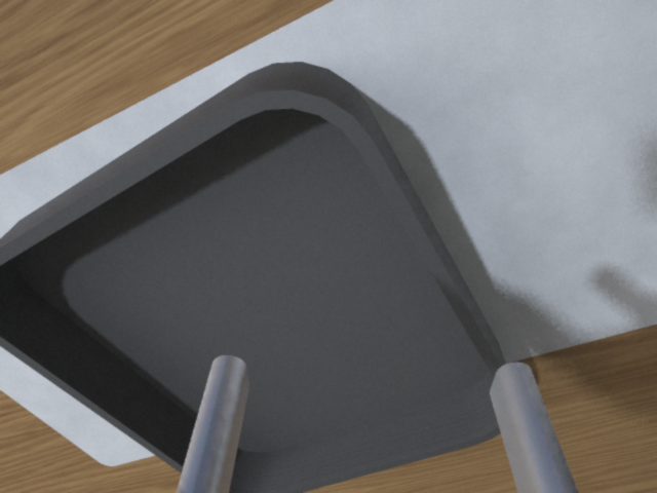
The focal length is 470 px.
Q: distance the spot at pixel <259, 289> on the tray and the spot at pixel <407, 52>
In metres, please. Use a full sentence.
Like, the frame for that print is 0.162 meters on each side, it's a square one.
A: Taking depth into account, the spot at pixel <259, 289> on the tray and the spot at pixel <407, 52> are 0.177 m apart.
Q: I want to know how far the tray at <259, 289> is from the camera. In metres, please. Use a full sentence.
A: The distance from the camera to the tray at <259, 289> is 0.324 m.
